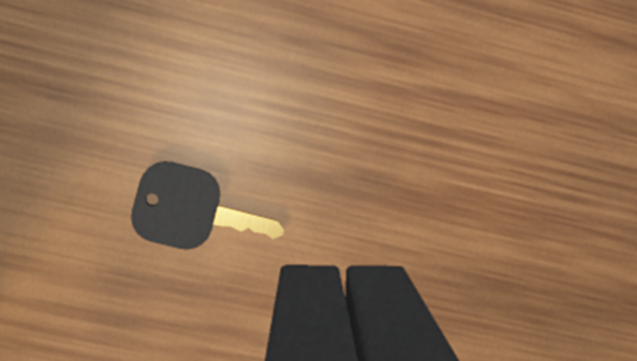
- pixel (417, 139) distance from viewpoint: 22.3 cm
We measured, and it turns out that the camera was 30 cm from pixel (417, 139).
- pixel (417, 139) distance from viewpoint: 30 cm
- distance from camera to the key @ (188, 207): 28.4 cm
